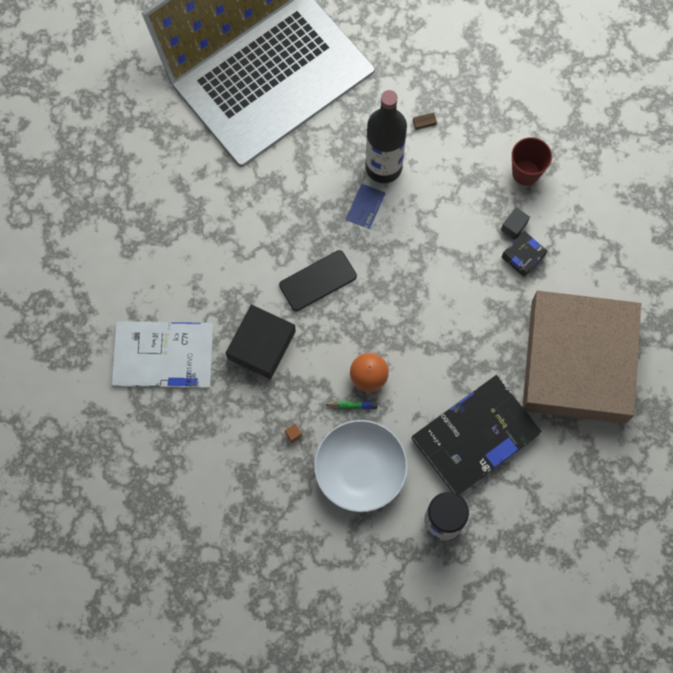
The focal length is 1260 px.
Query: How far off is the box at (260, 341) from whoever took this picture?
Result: Approx. 241 cm.
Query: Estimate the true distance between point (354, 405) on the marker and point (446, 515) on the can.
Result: Approx. 29 cm.
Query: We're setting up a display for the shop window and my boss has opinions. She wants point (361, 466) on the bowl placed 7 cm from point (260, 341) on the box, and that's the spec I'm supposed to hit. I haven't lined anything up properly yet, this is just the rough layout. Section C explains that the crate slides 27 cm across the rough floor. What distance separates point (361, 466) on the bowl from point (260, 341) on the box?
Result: Approx. 30 cm.
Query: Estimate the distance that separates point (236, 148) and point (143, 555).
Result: Approx. 84 cm.
